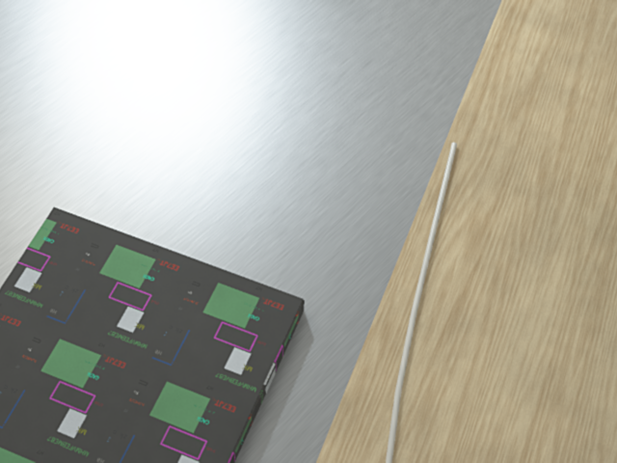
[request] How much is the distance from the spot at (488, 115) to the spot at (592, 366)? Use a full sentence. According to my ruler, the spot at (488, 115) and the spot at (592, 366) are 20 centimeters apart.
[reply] From the spot at (488, 115) to the spot at (592, 366) it is 20 centimeters.
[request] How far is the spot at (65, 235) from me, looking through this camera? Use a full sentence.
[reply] Along the camera's viewing axis, the spot at (65, 235) is 60.7 centimeters out.
